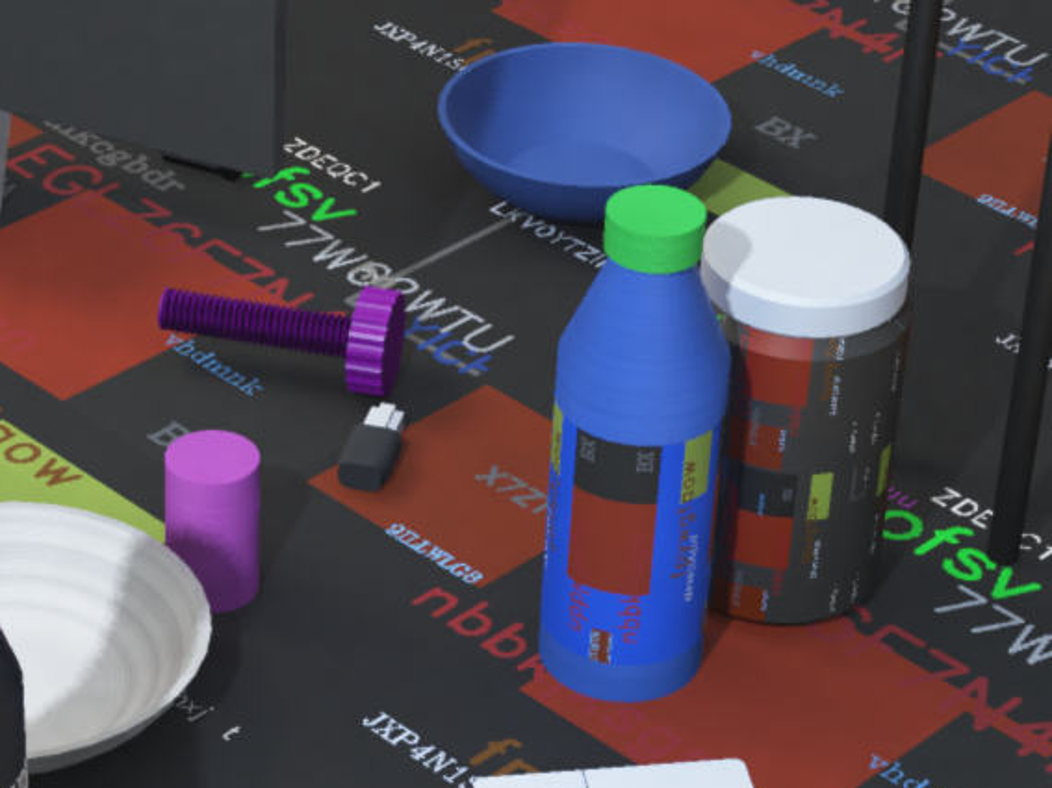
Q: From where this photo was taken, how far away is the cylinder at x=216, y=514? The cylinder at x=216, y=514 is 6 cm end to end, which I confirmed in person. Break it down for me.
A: Actual size = 6.0 cm, as given
Edge pixels: (212, 431), (212, 612)
Size in pixels = 612 - 431 = 181 px
Focal length ~ 3550 px
Depth = focal length * actual size / size in pixels = 3550 * 6.0 / 181 = 117.7 cm
